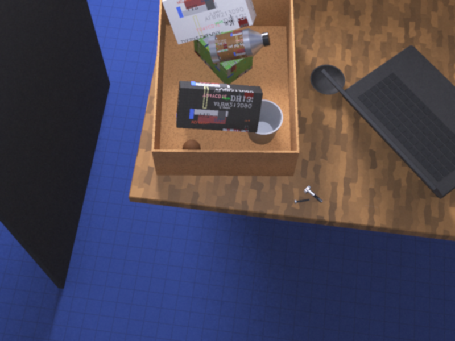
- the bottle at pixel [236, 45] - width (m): 0.06
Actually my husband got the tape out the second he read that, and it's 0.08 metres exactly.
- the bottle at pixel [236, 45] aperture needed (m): 0.08
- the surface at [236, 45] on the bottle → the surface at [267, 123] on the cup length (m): 0.26
